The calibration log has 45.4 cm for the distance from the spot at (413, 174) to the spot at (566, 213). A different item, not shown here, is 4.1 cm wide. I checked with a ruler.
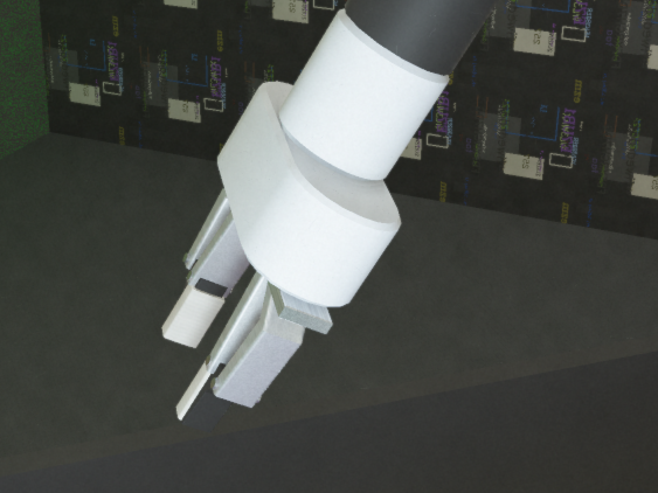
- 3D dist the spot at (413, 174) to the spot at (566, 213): 45.4 cm
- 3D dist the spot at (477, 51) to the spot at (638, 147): 50.2 cm
